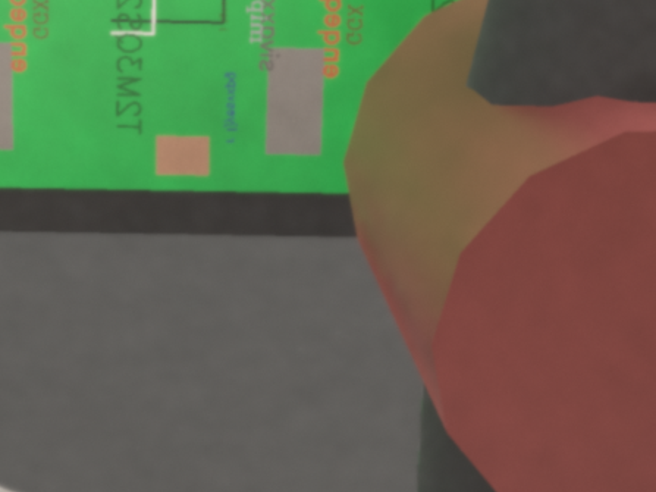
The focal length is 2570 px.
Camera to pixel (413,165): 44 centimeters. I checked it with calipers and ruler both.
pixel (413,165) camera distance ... 44 centimeters
